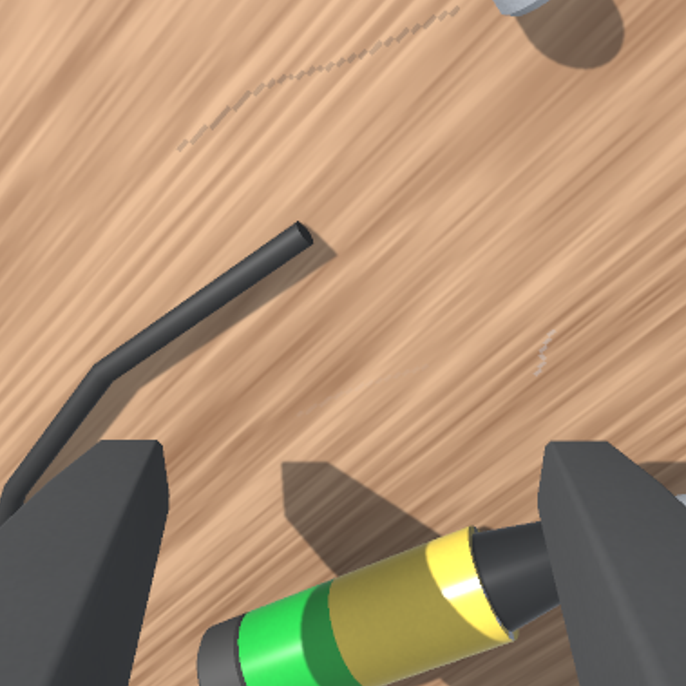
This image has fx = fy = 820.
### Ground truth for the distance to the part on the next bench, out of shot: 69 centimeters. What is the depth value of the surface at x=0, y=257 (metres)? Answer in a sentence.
The surface at x=0, y=257 is at a depth of 0.112 metres.

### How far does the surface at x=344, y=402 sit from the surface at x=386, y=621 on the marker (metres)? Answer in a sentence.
The straight-line distance between the surface at x=386, y=621 on the marker and the surface at x=344, y=402 is 0.034 metres.

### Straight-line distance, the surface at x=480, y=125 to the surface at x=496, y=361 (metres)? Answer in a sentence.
Measured point to point, the surface at x=480, y=125 and the surface at x=496, y=361 are 0.035 metres apart.

